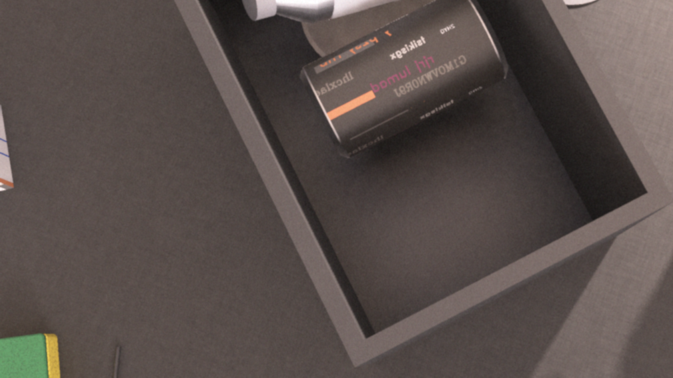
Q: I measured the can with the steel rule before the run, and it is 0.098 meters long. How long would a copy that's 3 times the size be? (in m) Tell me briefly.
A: It works out to 0.294 meters.
